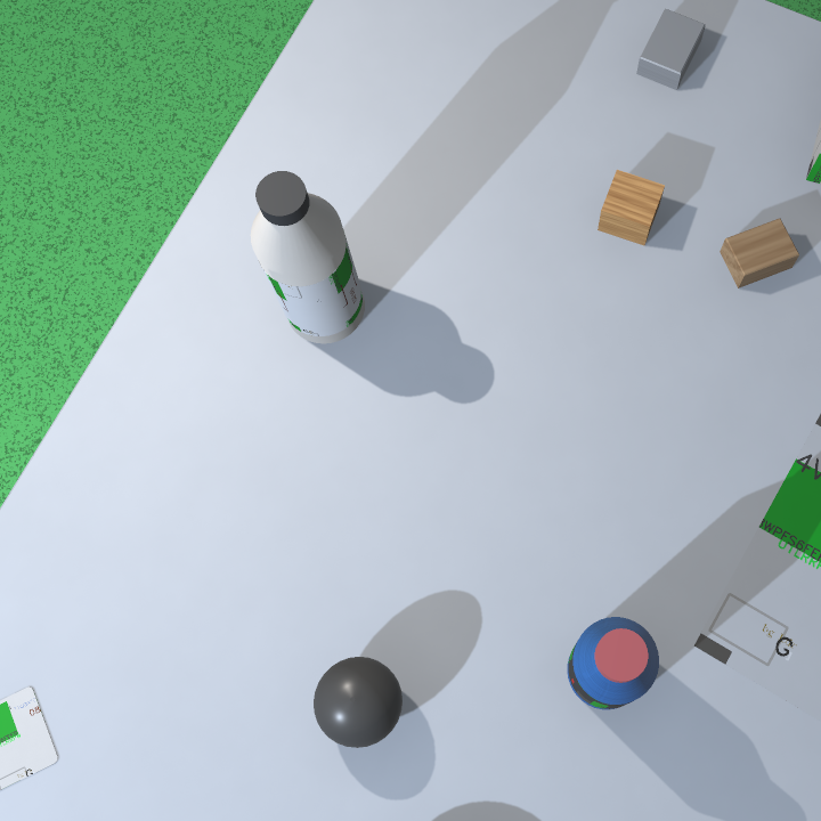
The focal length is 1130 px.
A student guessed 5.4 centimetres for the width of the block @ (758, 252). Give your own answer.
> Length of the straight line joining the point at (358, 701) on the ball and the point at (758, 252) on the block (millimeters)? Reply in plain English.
Straight-line distance, the point at (358, 701) on the ball to the point at (758, 252) on the block: 424 millimetres.
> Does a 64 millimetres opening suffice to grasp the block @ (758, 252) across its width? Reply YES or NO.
YES
